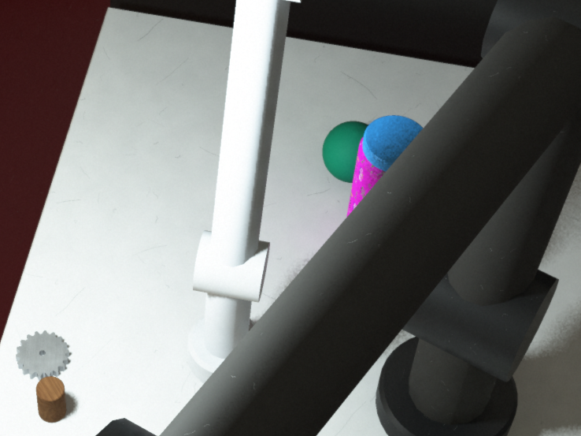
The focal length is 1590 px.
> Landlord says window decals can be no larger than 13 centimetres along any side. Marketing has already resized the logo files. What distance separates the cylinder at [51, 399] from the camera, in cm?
150 centimetres
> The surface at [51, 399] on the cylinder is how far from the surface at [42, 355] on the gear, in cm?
9 centimetres
